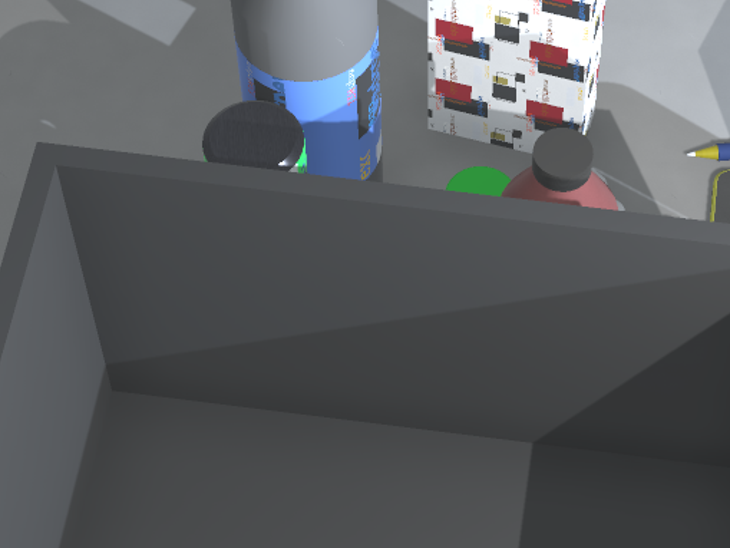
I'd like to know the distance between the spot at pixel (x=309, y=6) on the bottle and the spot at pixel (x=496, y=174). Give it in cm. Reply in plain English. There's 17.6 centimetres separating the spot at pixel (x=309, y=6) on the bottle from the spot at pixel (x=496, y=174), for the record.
It's 17.6 centimetres.

